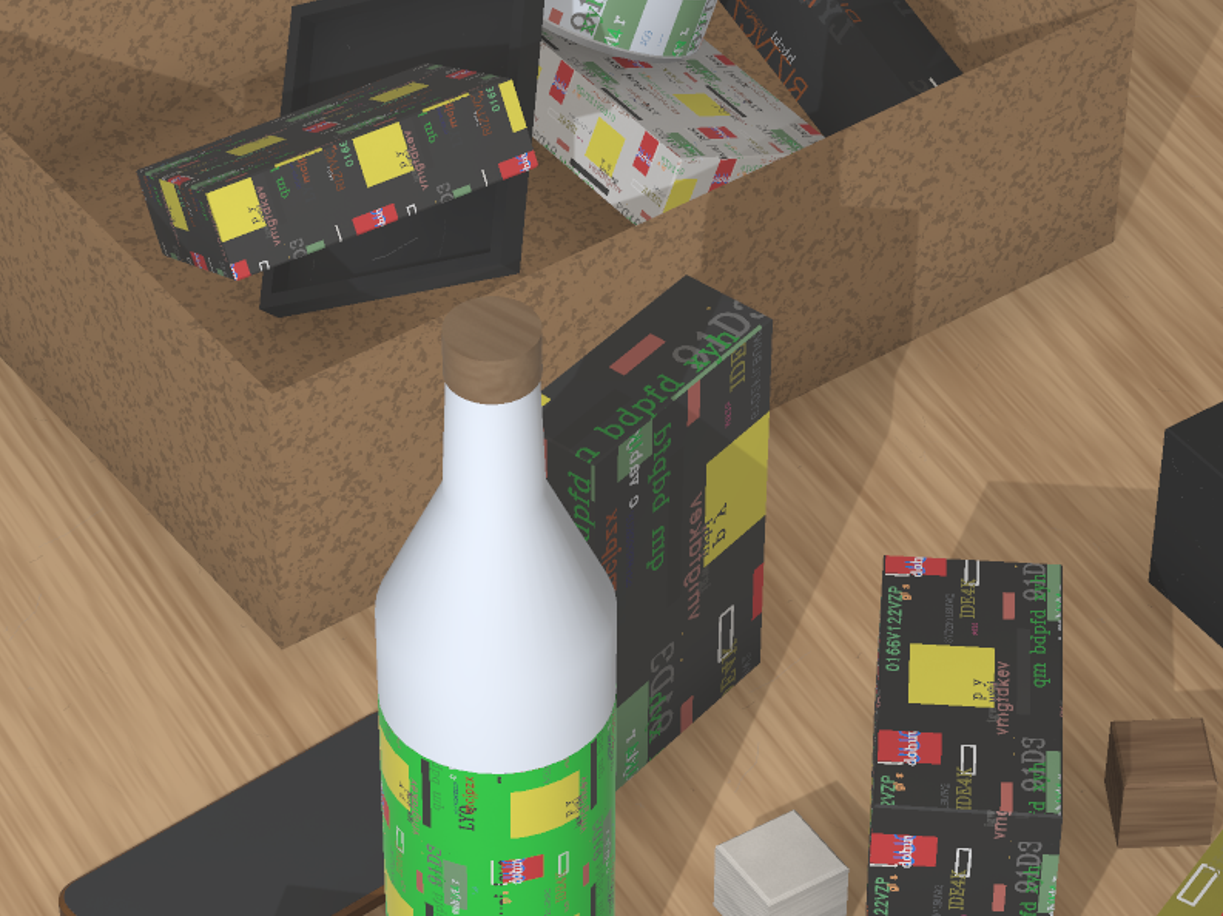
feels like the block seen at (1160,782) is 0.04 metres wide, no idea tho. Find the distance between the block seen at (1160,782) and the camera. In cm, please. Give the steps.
True size ≈ 3.8 cm
Opposite edges: (1106, 785), (1216, 781)
Apparent size = √((1216 - 1106)² + (785 - 781)²) = 110 px
Focal length ≈ 4760 px
Depth = focal length × true size / apparent size = 4760 × 3.8 / 110 = 164.4 cm
